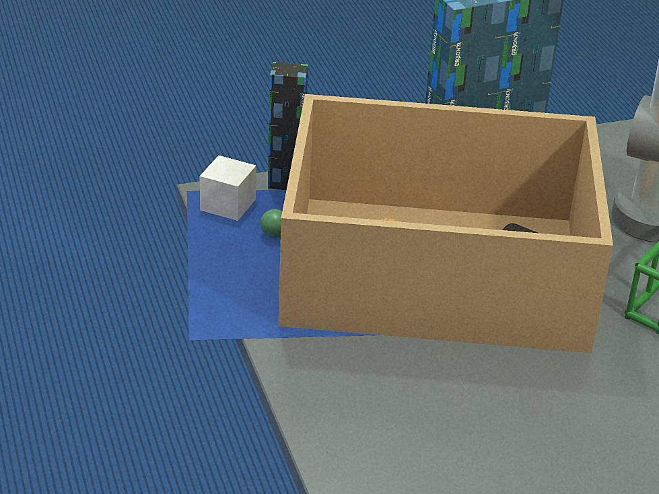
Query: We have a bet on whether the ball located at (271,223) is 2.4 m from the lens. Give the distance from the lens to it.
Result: Approximately 1.91 m
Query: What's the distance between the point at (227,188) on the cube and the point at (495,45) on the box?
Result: Approximately 0.43 m
